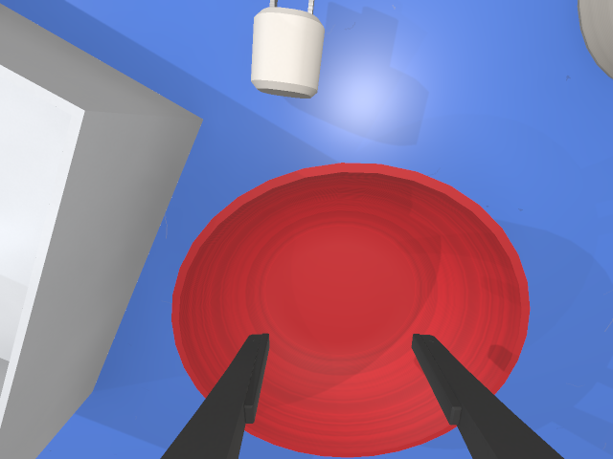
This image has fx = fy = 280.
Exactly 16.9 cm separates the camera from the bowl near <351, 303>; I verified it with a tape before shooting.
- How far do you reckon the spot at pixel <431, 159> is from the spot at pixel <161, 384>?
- 22.9 cm
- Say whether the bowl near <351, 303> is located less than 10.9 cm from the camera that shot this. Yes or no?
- no
